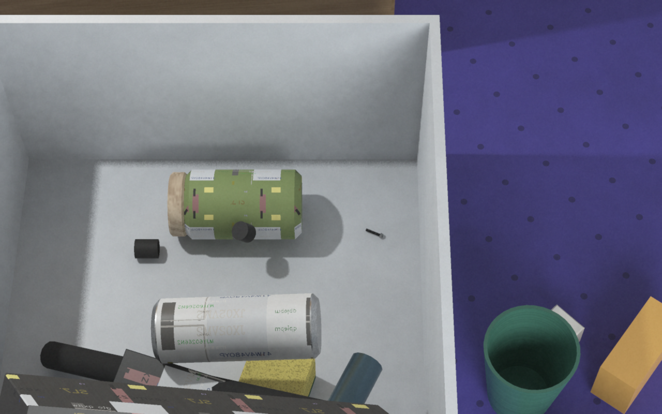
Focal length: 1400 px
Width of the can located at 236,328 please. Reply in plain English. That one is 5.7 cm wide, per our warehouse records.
For the can located at 236,328, the width is 5.7 cm.
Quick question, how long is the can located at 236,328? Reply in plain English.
The span of the can located at 236,328 along its longest direction is 15 cm.
